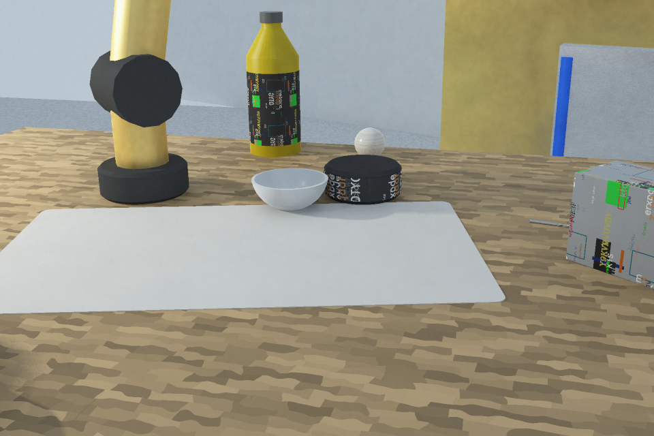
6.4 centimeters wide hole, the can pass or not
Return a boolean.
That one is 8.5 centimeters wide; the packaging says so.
False

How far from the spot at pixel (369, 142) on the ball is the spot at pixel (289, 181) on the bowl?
18.7 centimeters

